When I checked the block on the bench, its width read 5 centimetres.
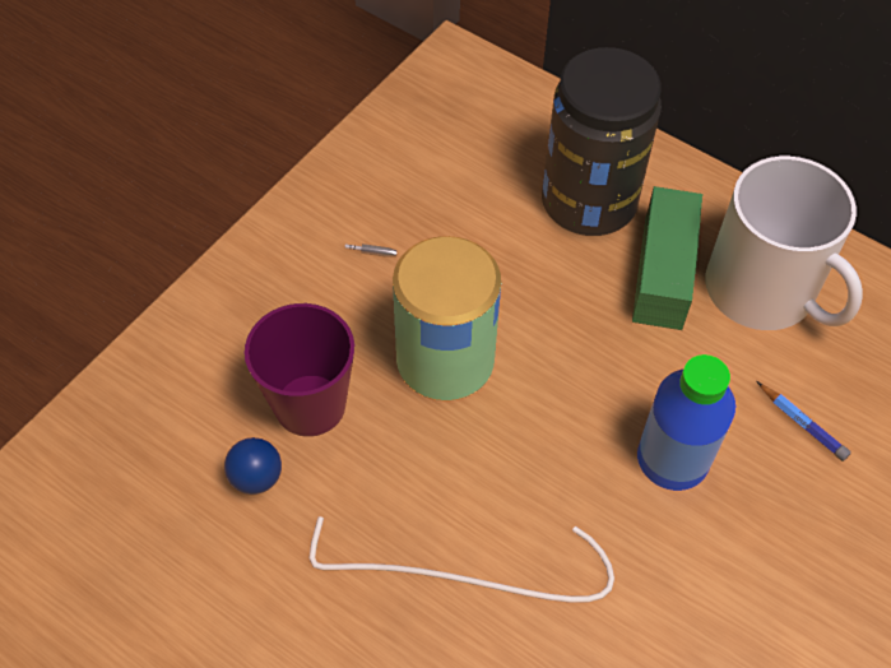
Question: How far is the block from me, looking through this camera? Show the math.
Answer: Real size = 5.0 cm (from the question)
Endpoints: (642, 254), (695, 261)
Size in pixels = √((695 − 642)² + (261 − 254)²) = 53 px
Focal length ≈ 1150 px
Distance = focal length × real size / size in pixels = 1150 × 5.0 / 53 = 108.5 cm
